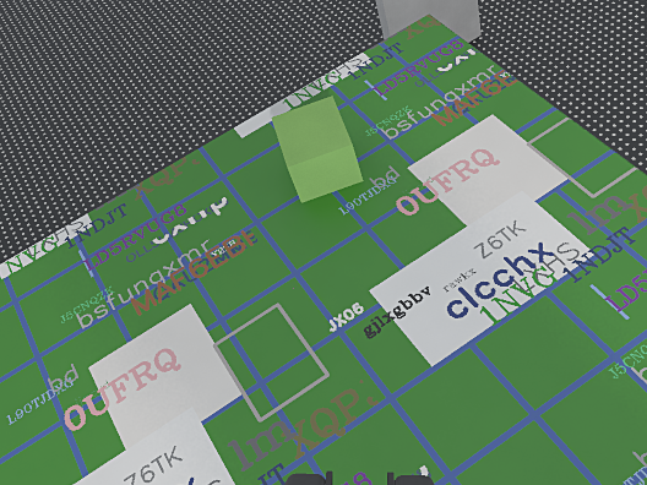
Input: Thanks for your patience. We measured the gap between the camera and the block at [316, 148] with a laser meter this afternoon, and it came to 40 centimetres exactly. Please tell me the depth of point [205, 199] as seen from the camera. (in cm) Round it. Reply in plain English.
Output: It's 44 centimetres away.
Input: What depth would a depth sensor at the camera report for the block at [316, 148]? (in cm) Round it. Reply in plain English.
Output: Based on your figure, 40 centimetres.
